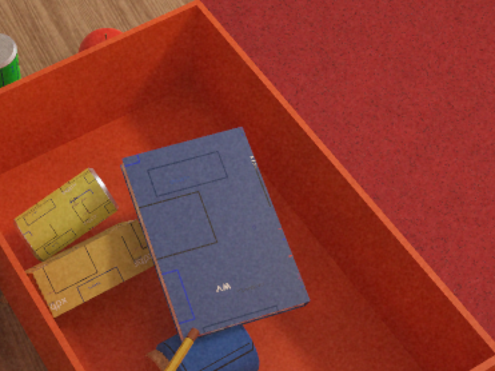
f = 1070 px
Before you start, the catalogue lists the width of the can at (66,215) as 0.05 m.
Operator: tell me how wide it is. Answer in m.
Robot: 0.05 m
